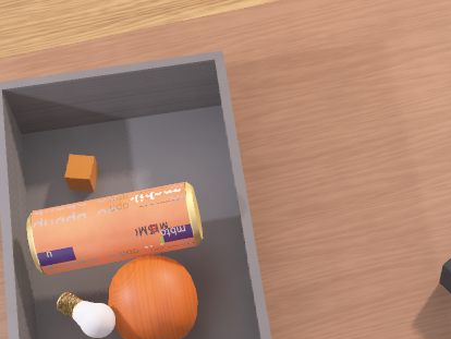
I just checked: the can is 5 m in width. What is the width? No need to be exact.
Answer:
5 m can't be right. It looks like about 5 centimeters.
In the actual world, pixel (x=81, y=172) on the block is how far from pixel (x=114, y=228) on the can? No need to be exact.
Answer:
12 centimeters.
